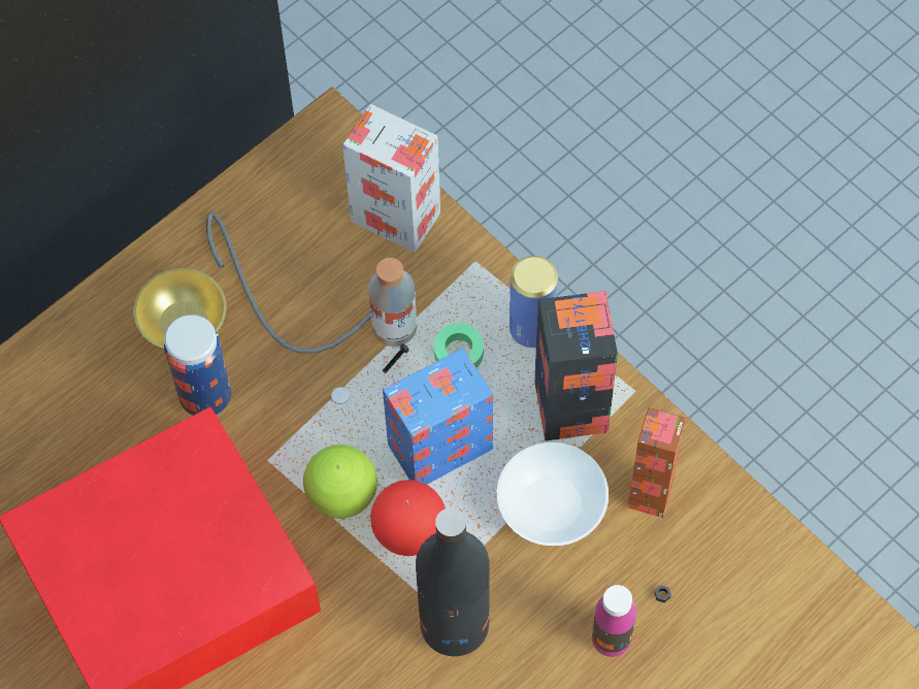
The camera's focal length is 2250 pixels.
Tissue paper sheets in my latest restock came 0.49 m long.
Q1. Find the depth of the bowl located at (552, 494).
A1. The depth is 2.53 m.

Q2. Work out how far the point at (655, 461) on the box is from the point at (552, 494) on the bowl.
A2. Close to 0.18 m.

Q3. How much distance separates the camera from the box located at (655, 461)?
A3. The depth is 2.39 m.

